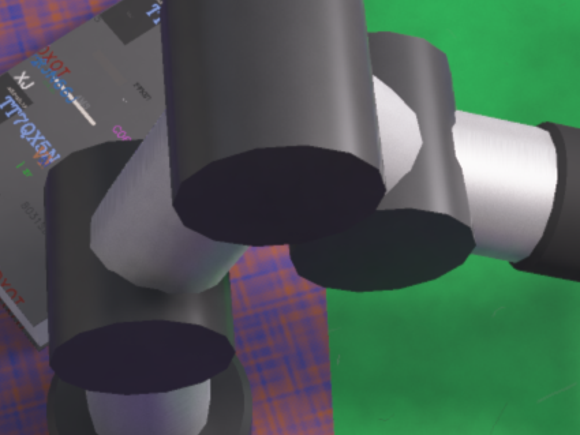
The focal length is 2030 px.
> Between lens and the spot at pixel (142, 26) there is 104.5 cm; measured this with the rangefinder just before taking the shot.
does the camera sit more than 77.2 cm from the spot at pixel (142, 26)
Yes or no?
Yes
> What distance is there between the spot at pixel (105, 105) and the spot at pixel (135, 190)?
28.1 cm
